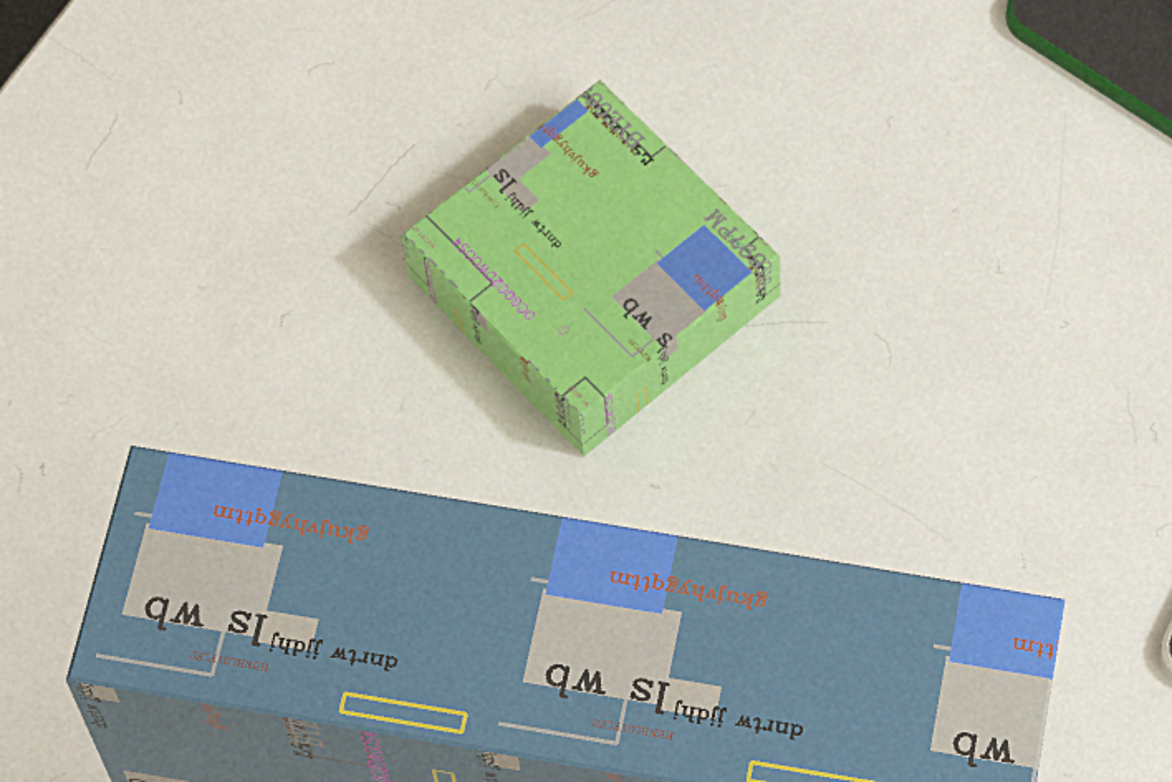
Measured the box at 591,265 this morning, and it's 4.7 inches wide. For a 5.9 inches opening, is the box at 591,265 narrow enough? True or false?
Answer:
true
